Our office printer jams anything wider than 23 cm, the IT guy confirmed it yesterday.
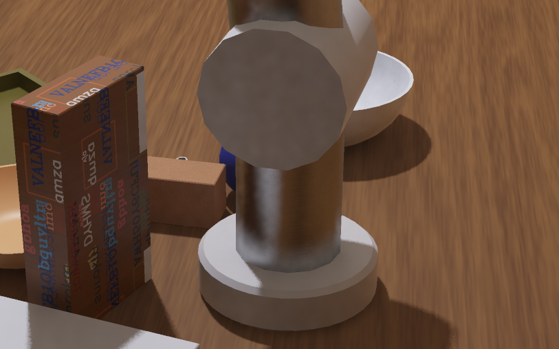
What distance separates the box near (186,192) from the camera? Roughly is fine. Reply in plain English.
The camera is 107 cm from the box near (186,192).
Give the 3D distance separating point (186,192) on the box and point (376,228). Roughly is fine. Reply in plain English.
Around 16 cm.
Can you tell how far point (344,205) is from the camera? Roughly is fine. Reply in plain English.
Depth: 112 cm.
